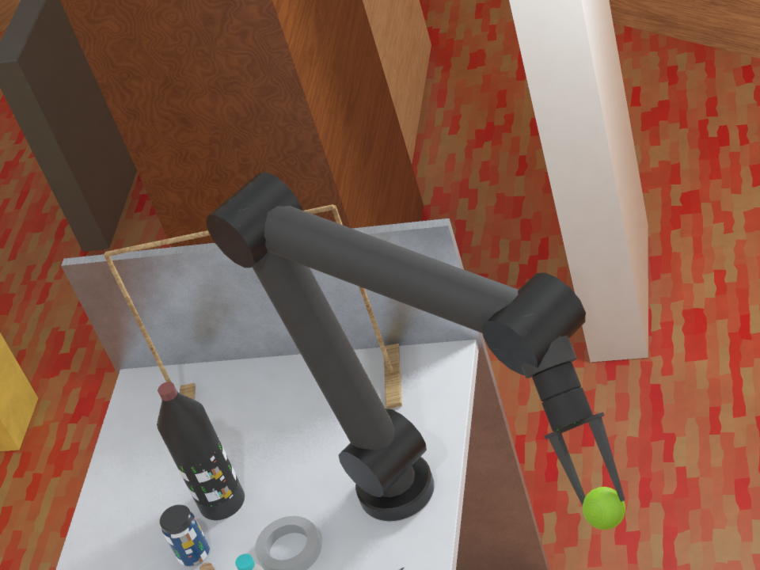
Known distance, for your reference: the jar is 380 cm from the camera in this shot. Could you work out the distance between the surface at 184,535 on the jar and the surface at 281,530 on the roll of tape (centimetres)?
24 cm
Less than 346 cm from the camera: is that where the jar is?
no
